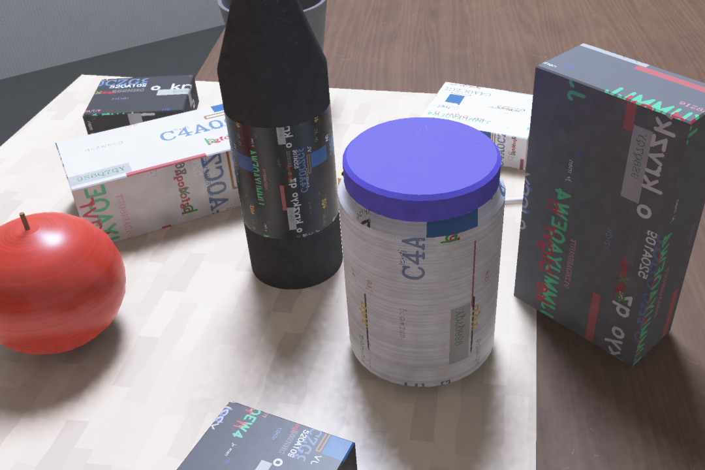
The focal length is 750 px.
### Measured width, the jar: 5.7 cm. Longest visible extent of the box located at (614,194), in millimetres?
113 mm

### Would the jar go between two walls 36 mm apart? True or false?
false

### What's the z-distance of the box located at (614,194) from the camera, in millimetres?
270 mm

